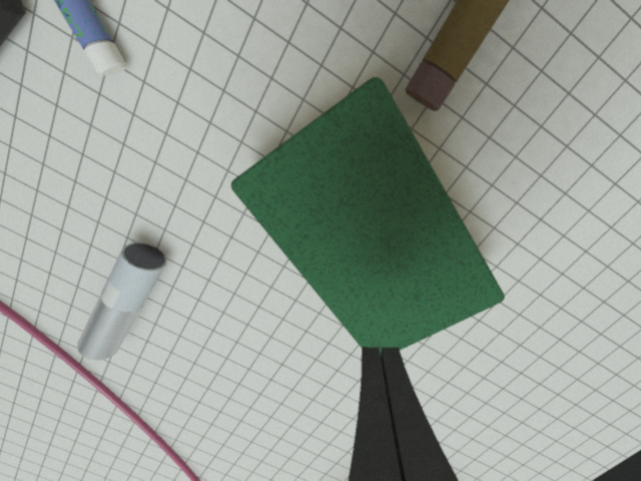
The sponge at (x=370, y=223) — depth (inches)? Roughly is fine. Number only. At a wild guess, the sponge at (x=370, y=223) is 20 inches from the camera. 4
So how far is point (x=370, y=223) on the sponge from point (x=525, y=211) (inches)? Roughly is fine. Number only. 3
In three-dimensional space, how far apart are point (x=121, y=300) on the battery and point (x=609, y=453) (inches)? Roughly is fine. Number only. 11
